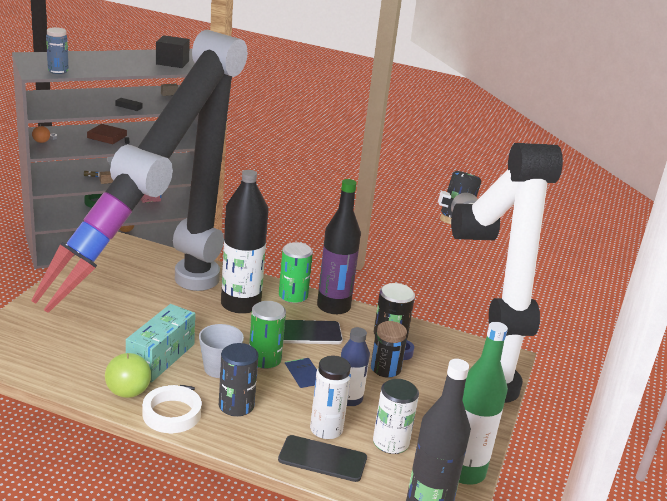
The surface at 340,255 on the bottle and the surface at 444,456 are 62 cm apart.
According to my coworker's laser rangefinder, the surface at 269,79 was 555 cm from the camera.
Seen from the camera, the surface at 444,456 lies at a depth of 136 cm.
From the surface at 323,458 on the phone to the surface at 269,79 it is 427 cm.
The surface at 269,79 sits 555 cm from the camera.
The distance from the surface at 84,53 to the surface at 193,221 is 168 cm.
